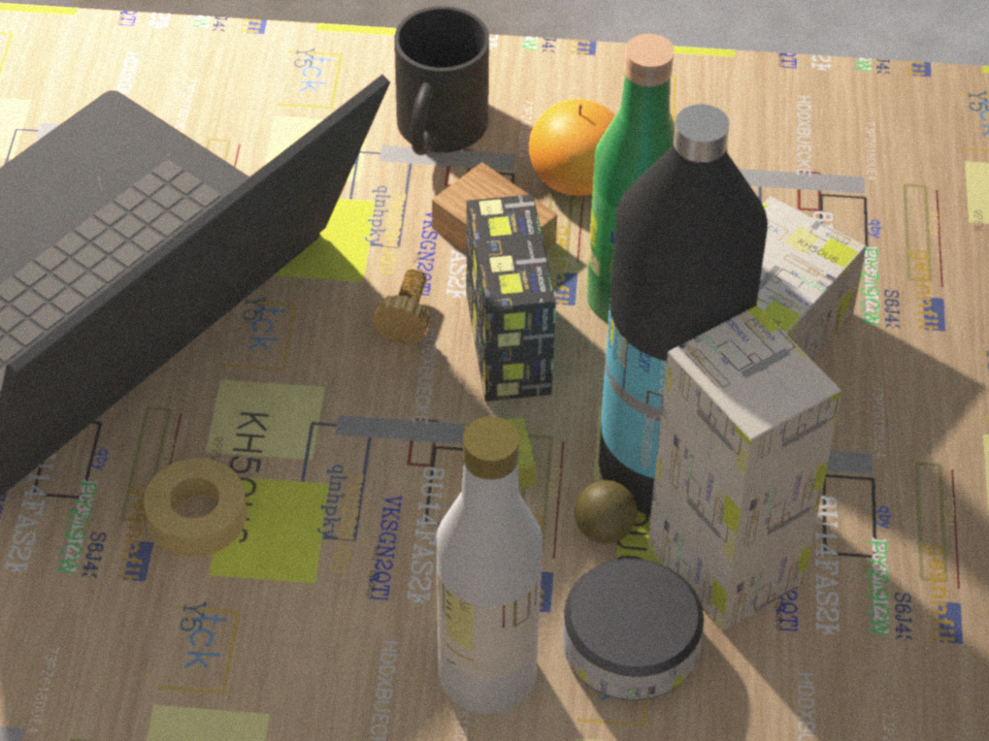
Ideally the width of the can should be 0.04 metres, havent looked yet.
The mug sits 1.68 metres from the camera.
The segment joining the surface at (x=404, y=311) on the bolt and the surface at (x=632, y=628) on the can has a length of 0.29 metres.
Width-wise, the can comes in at 0.08 metres.
